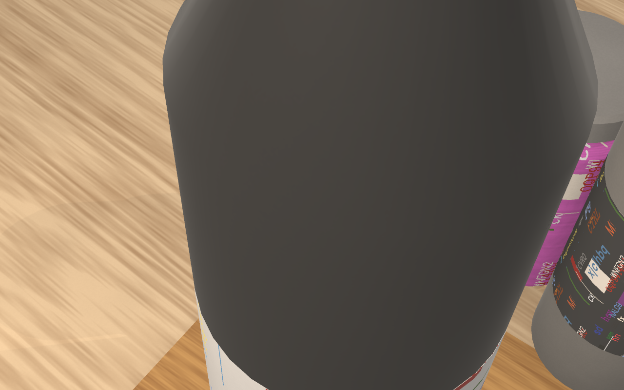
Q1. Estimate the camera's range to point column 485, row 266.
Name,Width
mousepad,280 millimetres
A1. 168 millimetres

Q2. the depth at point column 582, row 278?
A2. 338 millimetres

